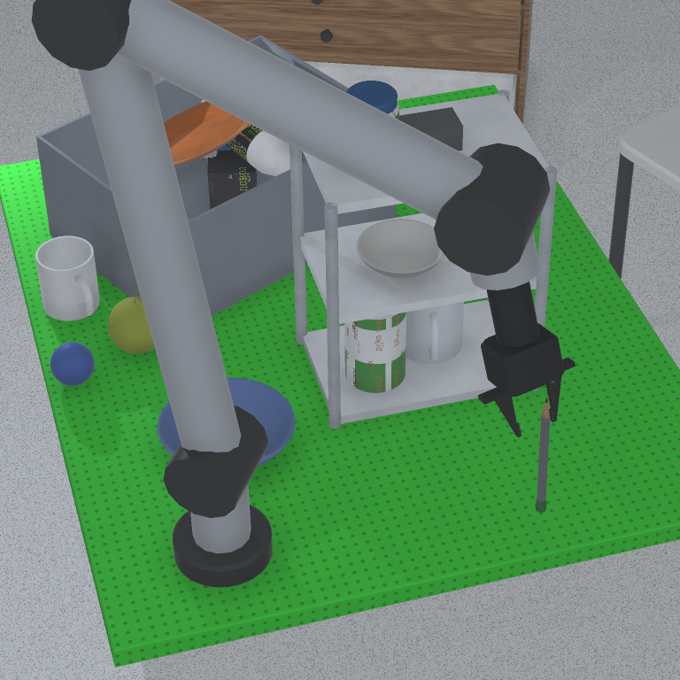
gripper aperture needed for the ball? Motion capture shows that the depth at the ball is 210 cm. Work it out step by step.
Distance = 210.0 cm, as given
Edges: (56, 379), (87, 348)
Apparent size = √((87 - 56)² + (379 - 348)²) = 44 px
Focal length ≈ 1830 px
Physical size = distance · apparent size / focal length = 210.0 · 44 / 1830 = 5.0 cm
